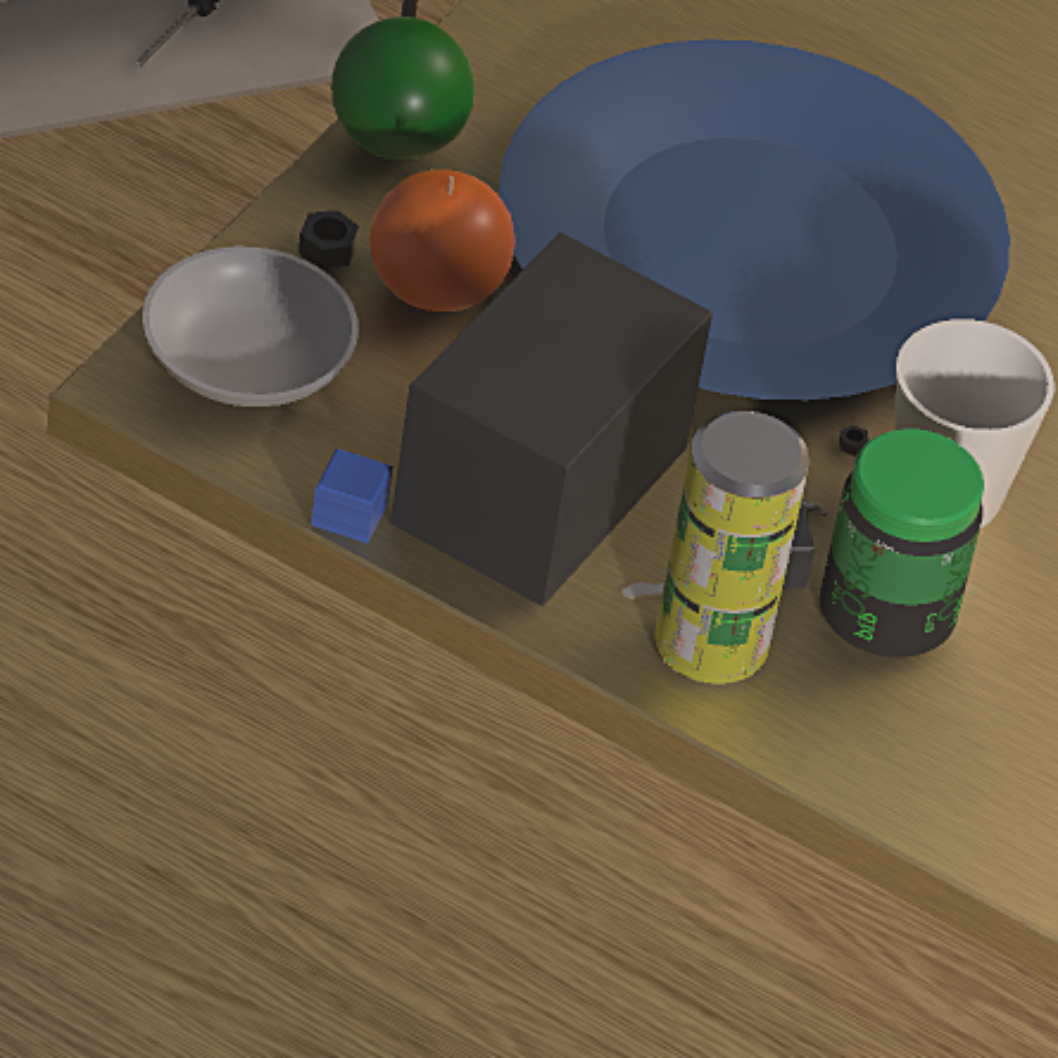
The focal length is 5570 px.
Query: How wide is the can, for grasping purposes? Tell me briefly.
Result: 0.05 meters
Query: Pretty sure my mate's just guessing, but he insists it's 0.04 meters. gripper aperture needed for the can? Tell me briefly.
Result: Maybe 0.05 meters.
